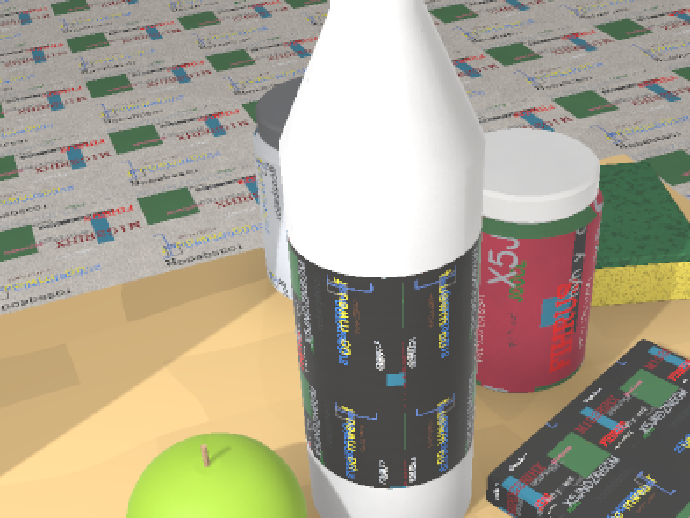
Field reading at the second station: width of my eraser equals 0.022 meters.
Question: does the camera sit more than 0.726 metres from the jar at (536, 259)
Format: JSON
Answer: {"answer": false}

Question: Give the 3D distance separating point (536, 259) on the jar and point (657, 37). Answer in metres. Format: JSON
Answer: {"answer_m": 2.28}

